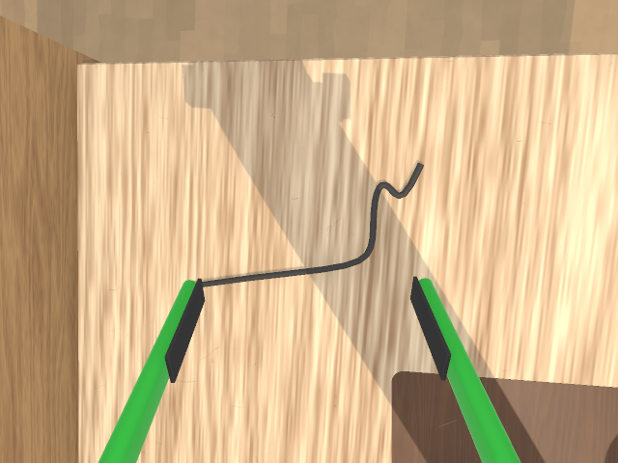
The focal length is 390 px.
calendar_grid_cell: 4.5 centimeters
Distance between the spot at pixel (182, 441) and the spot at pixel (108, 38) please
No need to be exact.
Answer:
128 centimeters
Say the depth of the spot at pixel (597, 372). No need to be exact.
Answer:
29 centimeters
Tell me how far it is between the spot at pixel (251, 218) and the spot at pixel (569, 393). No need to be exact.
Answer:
28 centimeters
